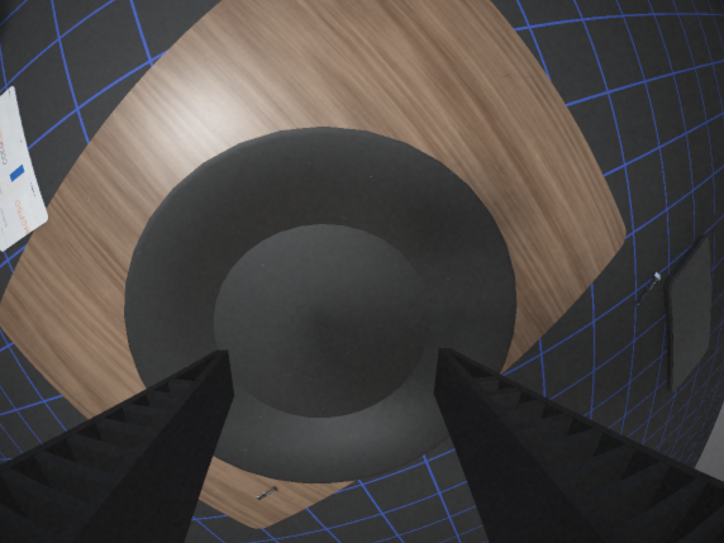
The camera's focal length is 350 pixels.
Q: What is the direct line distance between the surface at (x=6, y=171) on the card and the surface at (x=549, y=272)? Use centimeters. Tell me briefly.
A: 32.2 cm
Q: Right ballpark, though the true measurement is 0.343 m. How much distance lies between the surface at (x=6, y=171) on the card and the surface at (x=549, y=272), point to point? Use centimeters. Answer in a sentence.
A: It comes to 34.3 cm.
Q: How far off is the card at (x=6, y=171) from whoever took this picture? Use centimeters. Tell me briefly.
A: 12.6 cm from the camera.
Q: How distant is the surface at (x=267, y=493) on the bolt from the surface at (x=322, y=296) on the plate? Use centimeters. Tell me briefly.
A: Straight line: 16.4 cm.
